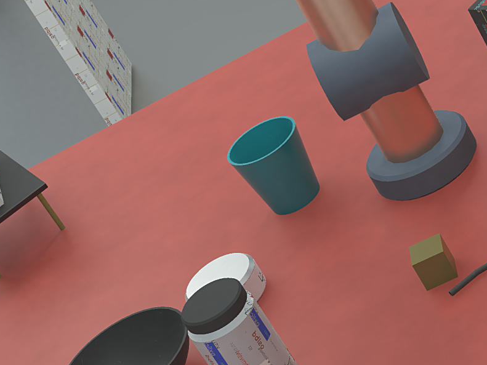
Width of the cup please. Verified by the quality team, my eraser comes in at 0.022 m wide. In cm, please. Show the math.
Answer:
Depth ≈ 179.8 cm
Edge pixels: (253, 188), (304, 144)
Span in pixels = √((304 − 253)² + (188 − 144)²) = 67 px
Focal length ≈ 1590 px
Physical span = depth × span in pixels / focal length = 179.8 × 67 / 1590 = 7.6 cm
